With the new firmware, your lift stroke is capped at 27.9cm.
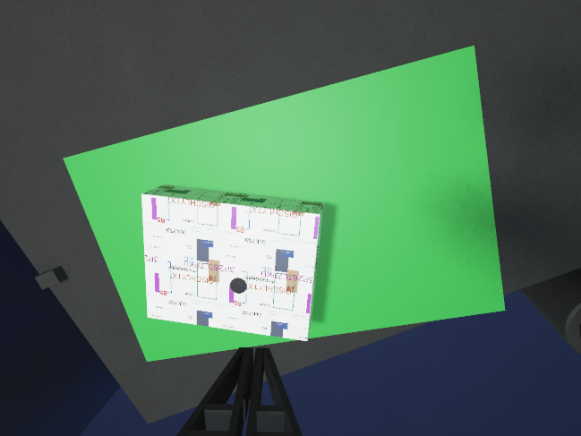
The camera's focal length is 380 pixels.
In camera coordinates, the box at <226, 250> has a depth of 44.2cm.
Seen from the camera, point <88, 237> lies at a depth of 53.6cm.
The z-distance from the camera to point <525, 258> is 45.1cm.
